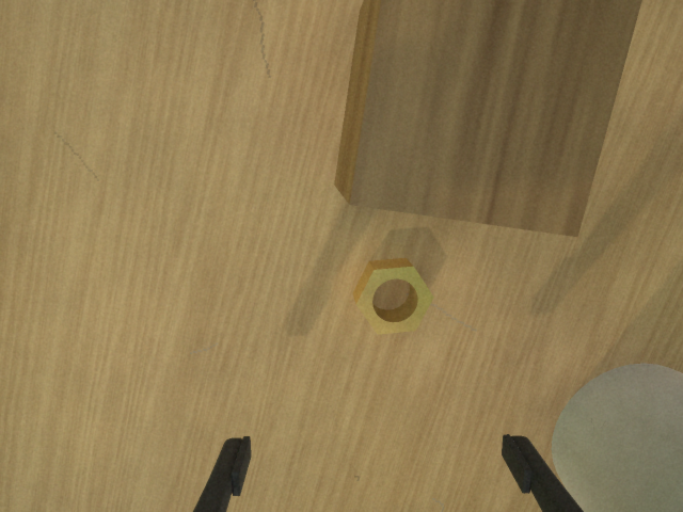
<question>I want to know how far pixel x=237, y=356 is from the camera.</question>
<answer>About 5.4 inches from the camera.</answer>
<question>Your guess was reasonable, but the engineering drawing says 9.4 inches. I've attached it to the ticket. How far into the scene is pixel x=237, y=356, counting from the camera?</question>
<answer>9.4 inches.</answer>
